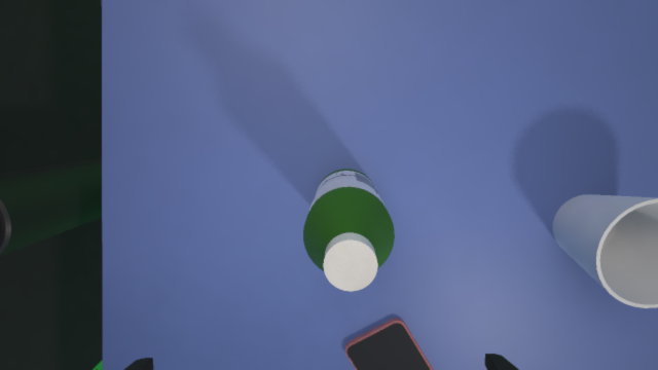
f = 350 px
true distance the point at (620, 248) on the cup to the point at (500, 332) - 6 inches
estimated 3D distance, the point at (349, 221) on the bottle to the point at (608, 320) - 14 inches
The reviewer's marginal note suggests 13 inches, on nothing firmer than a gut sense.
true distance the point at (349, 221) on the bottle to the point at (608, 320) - 14 inches
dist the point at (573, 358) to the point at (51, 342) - 33 inches
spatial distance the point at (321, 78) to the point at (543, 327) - 14 inches
